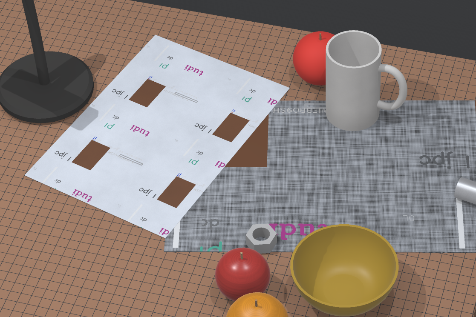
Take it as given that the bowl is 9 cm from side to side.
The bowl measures 9 cm across.
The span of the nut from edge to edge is 3 cm.
